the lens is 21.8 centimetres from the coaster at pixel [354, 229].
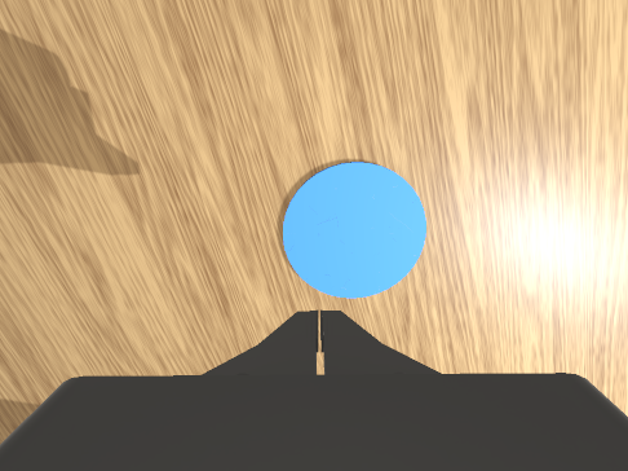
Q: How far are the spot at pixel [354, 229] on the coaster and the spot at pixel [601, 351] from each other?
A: It comes to 23.2 centimetres.
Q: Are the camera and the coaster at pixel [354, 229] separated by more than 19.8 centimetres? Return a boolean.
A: True
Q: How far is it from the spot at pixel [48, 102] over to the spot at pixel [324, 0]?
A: Straight line: 18 centimetres.
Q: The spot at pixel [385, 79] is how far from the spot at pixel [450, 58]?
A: Straight line: 4 centimetres.
